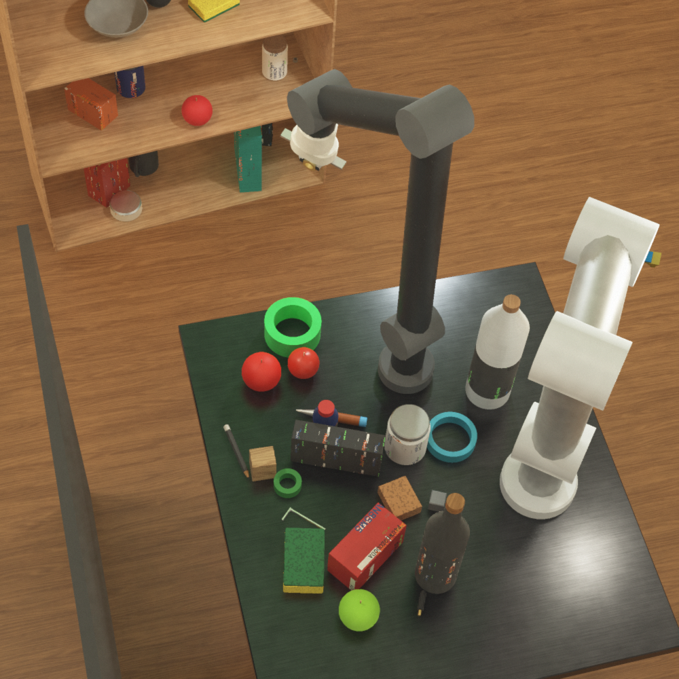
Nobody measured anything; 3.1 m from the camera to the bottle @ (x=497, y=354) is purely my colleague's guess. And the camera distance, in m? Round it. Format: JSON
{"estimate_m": 2.5}
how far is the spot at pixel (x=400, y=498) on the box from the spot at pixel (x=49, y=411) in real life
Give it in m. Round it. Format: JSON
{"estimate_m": 0.7}
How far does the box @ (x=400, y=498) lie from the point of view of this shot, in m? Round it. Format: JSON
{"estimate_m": 2.6}
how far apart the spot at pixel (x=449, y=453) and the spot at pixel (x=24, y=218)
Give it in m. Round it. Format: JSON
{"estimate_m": 1.6}
